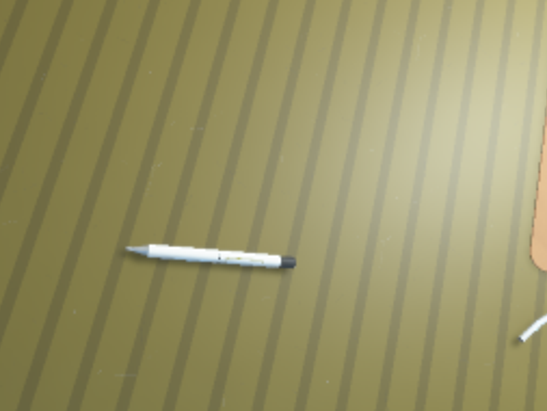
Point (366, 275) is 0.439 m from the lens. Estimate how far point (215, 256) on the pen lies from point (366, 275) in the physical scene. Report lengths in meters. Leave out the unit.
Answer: 0.116
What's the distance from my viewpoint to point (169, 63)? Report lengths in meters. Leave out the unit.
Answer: 0.429
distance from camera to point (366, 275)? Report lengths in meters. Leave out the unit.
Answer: 0.439
